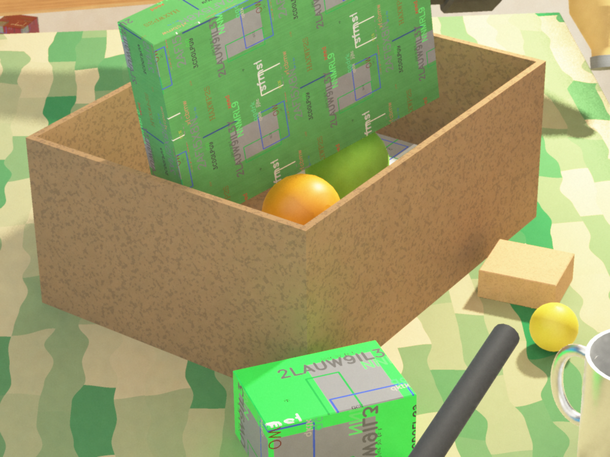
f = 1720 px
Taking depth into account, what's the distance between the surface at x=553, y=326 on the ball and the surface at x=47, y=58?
I get 0.85 m.
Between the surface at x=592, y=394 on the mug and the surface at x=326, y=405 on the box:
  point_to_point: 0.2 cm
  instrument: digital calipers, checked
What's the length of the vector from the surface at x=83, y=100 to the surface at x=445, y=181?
Straight line: 0.59 m.
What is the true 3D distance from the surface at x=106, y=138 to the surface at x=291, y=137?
I'd say 0.19 m.
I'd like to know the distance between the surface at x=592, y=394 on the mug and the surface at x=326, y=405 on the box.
That 0.2 cm doesn't fit this picture. I'd estimate 0.2 m.
